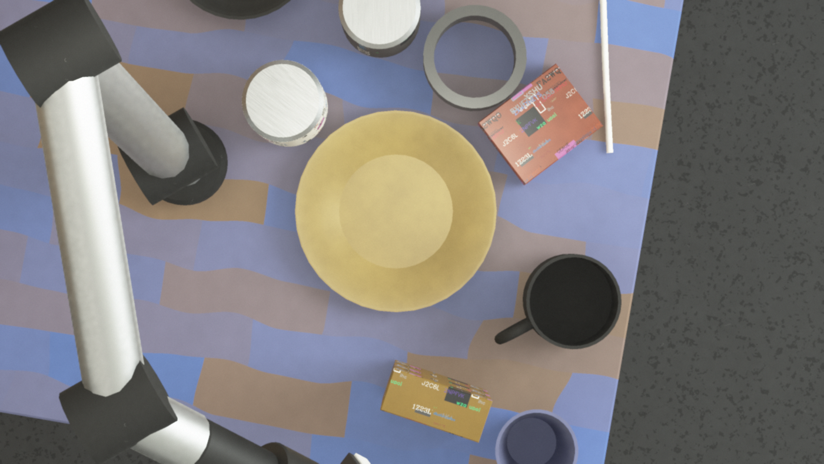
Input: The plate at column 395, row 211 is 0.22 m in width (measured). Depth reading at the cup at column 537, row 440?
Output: 2.76 m.
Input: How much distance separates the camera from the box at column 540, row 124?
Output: 2.74 m.
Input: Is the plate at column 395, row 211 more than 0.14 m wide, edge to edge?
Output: Yep.
